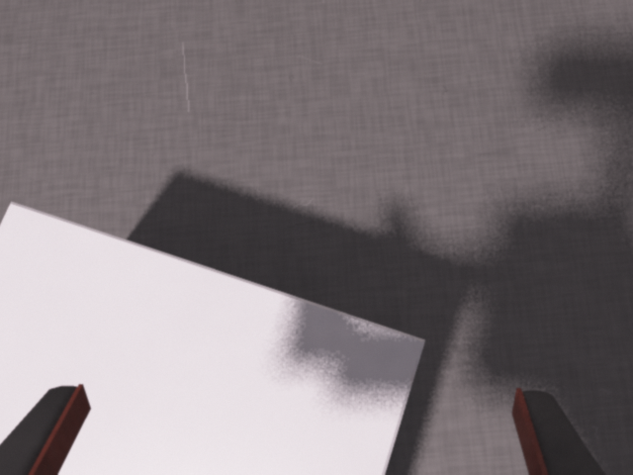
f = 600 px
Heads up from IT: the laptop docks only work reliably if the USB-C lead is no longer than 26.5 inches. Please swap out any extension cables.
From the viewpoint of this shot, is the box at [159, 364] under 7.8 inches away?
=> yes
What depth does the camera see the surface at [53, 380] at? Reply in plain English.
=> Along the camera's viewing axis, the surface at [53, 380] is 6.6 inches out.
